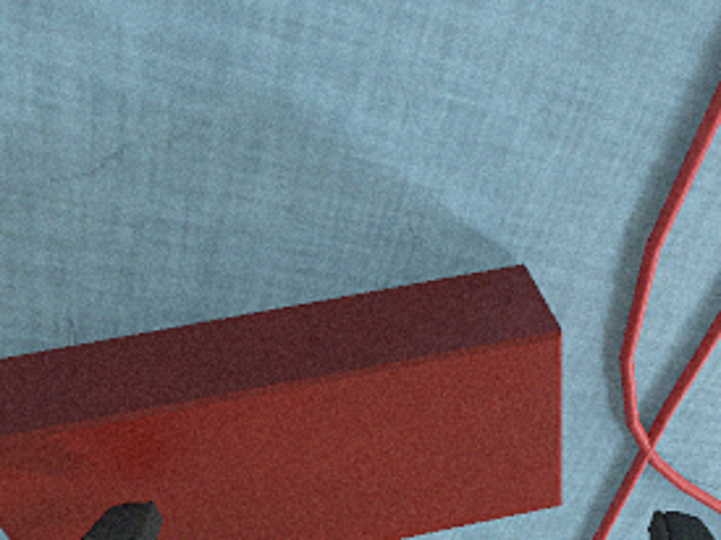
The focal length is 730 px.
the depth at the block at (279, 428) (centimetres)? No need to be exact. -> Approximately 12 cm.
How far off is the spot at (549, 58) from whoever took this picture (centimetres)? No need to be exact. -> Approximately 12 cm.
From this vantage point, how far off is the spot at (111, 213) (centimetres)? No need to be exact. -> Approximately 13 cm.
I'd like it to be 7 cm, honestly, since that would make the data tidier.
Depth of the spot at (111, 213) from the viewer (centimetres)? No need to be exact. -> Approximately 13 cm.
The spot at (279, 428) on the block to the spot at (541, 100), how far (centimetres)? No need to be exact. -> Approximately 7 cm.
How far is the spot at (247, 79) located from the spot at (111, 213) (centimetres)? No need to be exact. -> Approximately 3 cm.
